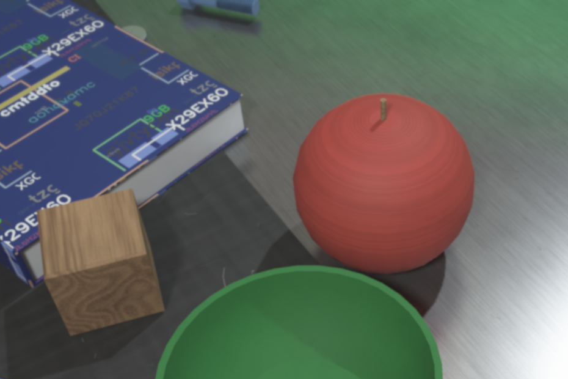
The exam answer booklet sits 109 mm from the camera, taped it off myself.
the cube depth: 355 mm
